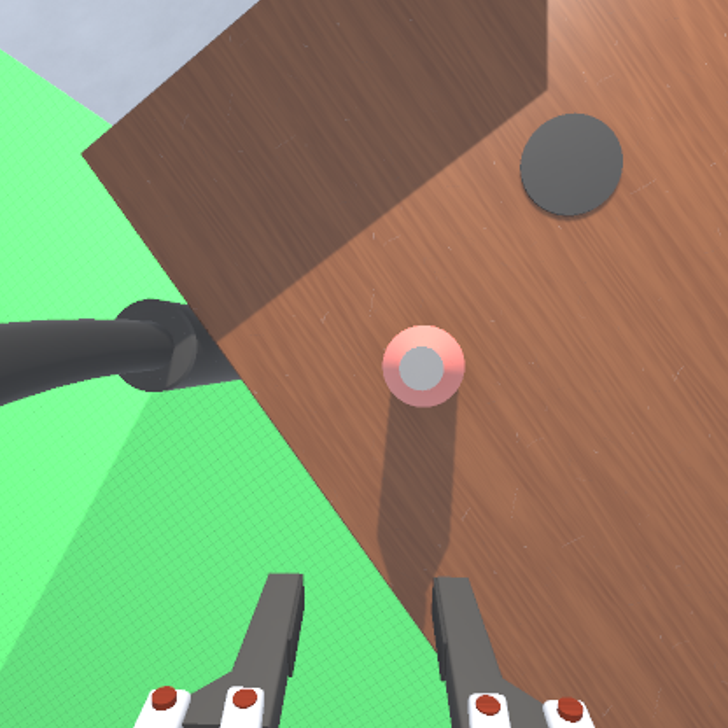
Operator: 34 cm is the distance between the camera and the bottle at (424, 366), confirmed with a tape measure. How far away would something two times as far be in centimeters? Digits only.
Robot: 68
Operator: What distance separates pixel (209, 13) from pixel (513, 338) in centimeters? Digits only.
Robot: 45.6
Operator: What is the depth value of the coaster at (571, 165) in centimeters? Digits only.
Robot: 45.5
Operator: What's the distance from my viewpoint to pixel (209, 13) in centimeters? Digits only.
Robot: 64.6
